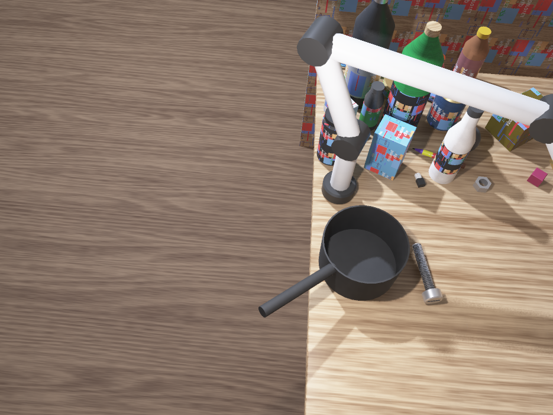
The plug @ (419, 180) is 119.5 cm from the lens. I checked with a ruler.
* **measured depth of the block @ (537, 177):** 119.5 cm
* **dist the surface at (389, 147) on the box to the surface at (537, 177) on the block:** 36.5 cm
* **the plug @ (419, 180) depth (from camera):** 119.5 cm
